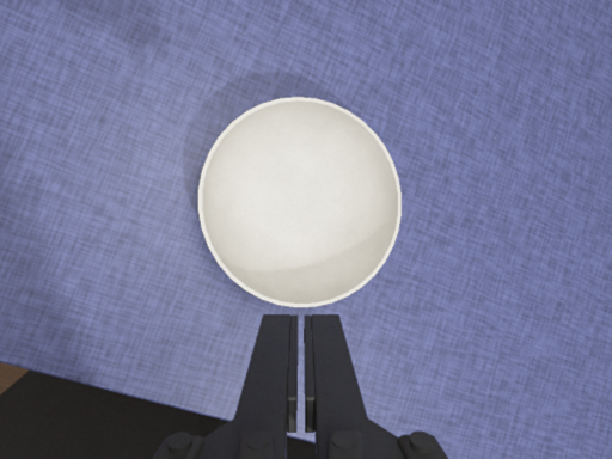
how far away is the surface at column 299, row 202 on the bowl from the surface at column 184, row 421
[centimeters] ~93 centimetres
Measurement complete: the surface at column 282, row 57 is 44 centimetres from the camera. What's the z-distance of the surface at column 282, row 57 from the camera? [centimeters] 44 centimetres
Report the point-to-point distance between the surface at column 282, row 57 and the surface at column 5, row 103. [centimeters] ~25 centimetres
